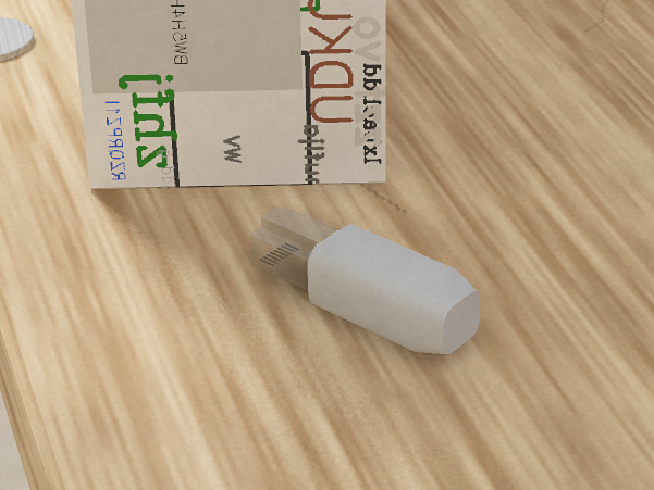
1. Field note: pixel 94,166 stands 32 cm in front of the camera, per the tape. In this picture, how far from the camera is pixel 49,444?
~26.6 cm.
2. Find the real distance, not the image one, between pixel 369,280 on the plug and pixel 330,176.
~4.5 cm.
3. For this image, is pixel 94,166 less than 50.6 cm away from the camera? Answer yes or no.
Yes.
